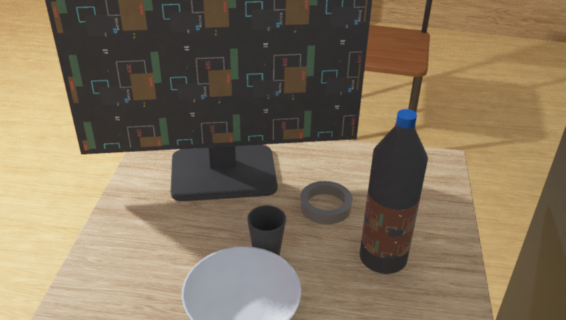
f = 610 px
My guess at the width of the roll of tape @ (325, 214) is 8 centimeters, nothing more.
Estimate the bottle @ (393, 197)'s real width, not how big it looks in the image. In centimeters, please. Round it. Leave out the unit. 8
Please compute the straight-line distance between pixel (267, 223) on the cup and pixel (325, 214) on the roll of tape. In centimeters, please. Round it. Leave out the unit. 13
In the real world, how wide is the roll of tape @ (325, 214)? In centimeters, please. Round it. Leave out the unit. 10
